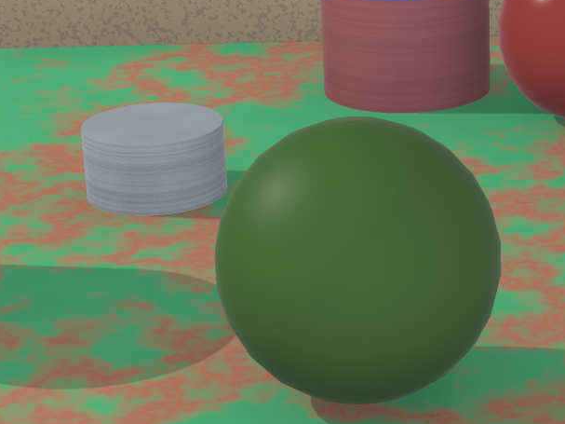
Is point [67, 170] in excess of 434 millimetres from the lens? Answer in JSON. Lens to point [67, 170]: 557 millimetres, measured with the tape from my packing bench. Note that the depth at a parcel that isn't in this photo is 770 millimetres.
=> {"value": true}
